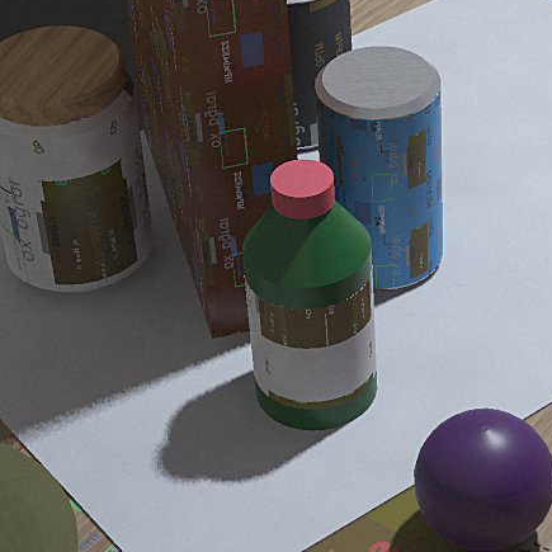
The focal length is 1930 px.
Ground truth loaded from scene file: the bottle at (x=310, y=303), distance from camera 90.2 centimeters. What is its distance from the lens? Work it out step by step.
Distance = 90.2 cm, as given
There's nothing to calculate: the depth is 90.2 cm.
